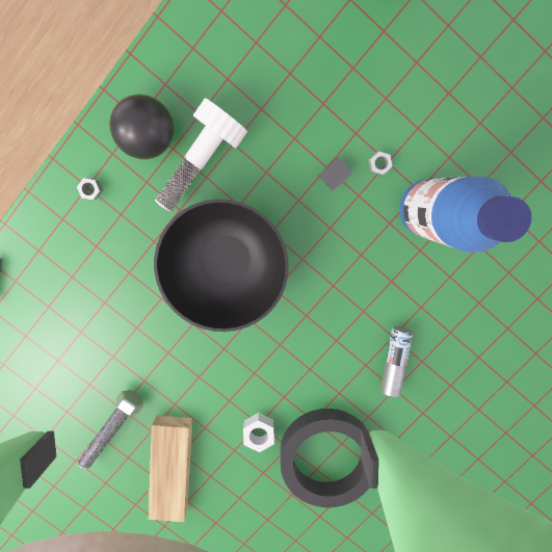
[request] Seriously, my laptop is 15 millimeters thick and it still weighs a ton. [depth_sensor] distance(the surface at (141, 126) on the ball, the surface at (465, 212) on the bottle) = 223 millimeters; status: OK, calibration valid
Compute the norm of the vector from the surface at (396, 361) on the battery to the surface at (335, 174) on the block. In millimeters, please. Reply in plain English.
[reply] I get 164 millimeters.
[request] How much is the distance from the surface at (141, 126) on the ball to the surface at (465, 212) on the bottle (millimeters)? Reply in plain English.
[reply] It's 223 millimeters, as stated.
